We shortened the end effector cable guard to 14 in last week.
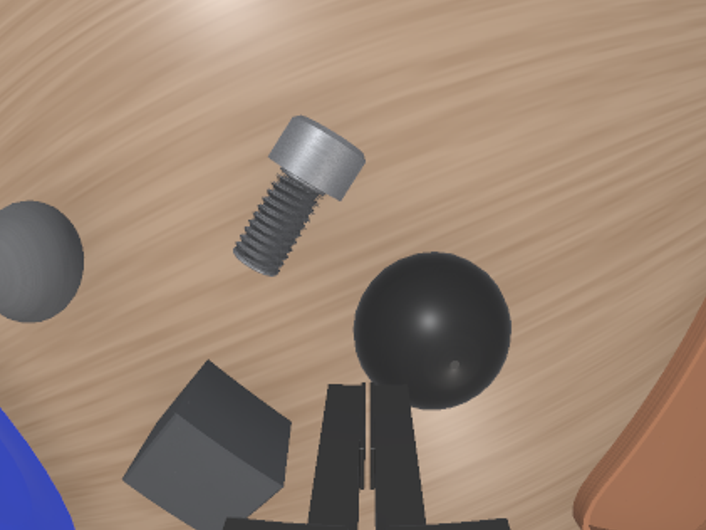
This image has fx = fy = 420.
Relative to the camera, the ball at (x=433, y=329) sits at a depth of 4.7 in.
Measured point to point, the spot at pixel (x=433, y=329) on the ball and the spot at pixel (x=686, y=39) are 8.6 in apart.
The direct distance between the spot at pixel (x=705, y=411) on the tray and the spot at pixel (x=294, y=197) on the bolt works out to 11.8 in.
